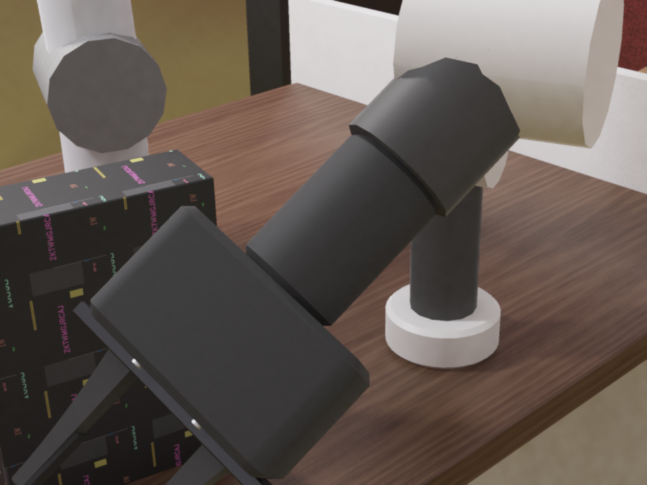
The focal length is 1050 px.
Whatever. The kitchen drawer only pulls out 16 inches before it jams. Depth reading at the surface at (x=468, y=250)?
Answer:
Around 32.2 inches.
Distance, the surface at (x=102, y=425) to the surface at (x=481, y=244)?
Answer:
Around 18.7 inches.
